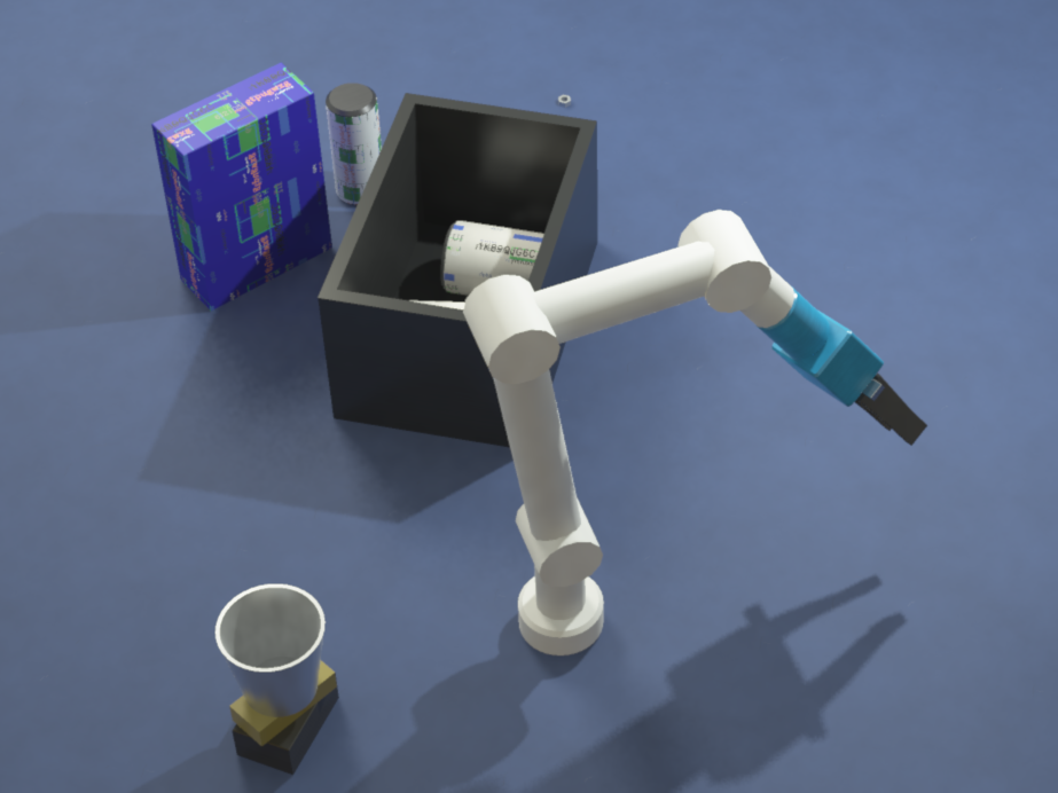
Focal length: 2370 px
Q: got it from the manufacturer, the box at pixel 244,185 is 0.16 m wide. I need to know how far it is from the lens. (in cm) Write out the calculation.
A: Physical span: about 16.0 cm, as given
Opposite edges: (167, 201), (322, 172)
Apparent span = sqrt((322 - 167)^2 + (201 - 172)^2) = 158 px
Depth = focal length * physical span / apparent span = 2370 * 16.0 / 158 = 240.0 cm
